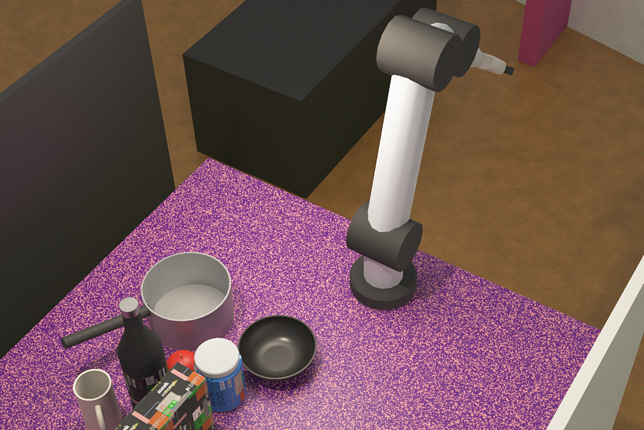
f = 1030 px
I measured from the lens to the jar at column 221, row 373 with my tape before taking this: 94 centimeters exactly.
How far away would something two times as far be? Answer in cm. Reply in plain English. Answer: That comes to 188 centimeters.
